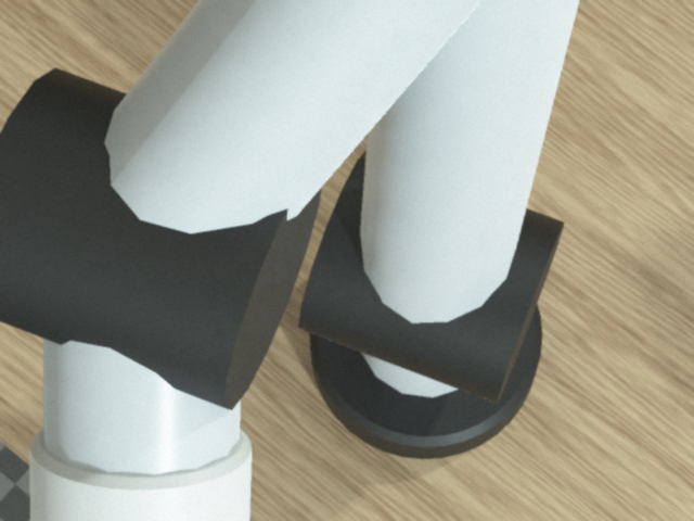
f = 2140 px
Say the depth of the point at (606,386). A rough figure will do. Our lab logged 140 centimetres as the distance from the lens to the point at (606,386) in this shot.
140 centimetres.
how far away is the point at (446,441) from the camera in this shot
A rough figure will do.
135 centimetres.
